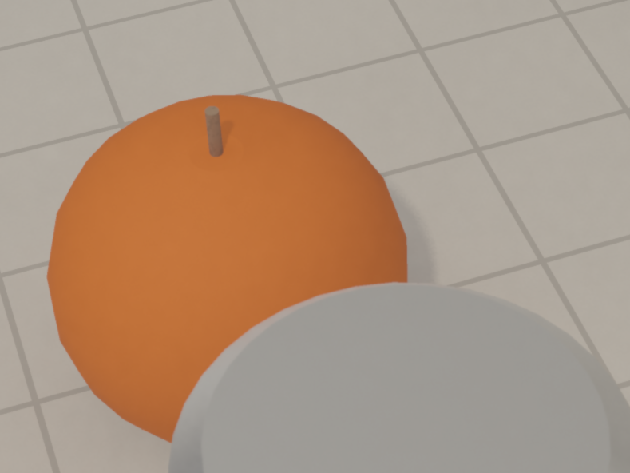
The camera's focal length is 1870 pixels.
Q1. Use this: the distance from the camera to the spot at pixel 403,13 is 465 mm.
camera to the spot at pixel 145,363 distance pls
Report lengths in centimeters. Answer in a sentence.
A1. The camera is separated from the spot at pixel 145,363 by 33.5cm.

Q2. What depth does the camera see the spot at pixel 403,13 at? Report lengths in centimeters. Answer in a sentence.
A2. The depth of the spot at pixel 403,13 is 46.5cm.

